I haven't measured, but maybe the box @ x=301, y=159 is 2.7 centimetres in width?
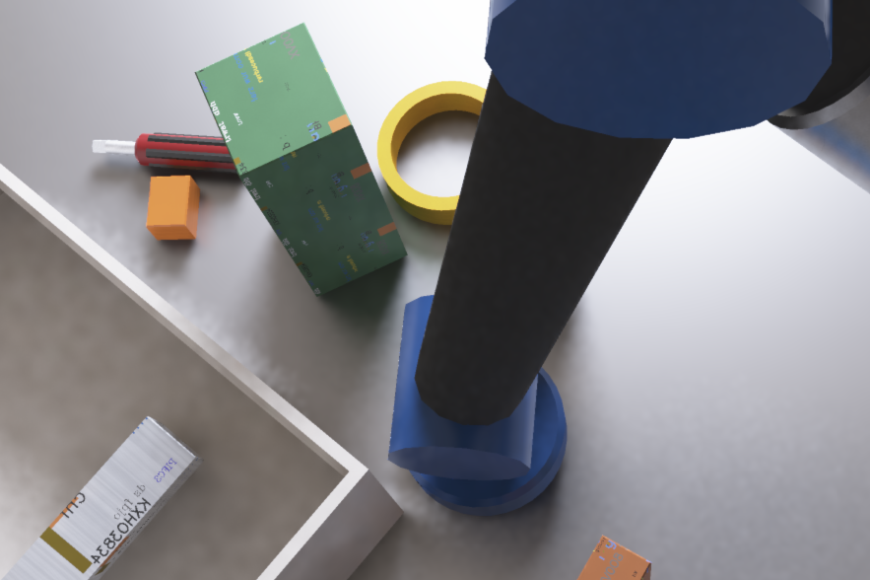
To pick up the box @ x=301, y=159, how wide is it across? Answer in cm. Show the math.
Distance ~ 73.2 cm
Edges: (246, 188), (357, 138)
Size in the image = sqrt((357 - 246)**2 + (188 - 138)**2) = 122 px
Focal length ~ 1340 px
Physical size = distance * size in the image / focal length = 73.2 * 122 / 1340 = 6.7 cm
